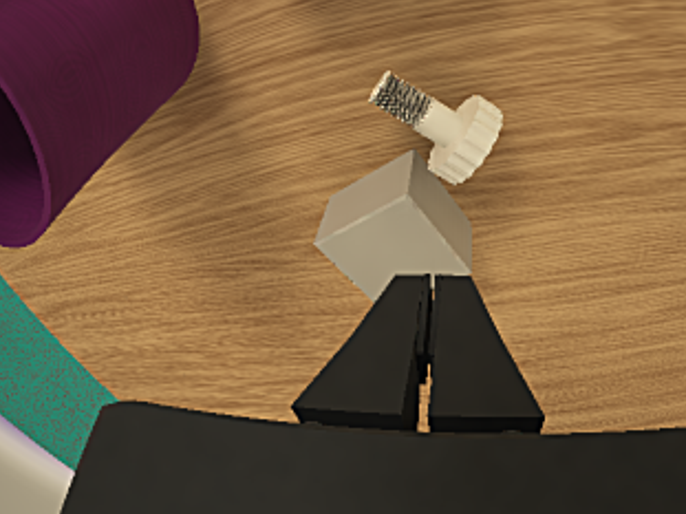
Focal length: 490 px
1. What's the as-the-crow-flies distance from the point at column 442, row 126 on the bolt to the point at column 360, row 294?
14.1 cm
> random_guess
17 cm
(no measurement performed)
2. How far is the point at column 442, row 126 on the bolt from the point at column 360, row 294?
14.1 cm
